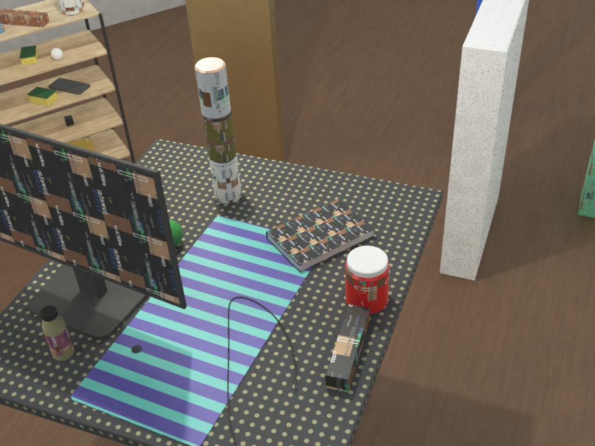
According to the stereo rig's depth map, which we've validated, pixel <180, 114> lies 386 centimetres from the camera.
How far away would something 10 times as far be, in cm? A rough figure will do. 3860 centimetres
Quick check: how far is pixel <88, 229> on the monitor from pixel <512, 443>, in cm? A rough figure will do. Approximately 149 centimetres
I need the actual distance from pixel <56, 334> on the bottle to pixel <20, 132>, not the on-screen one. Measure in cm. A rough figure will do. Approximately 40 centimetres
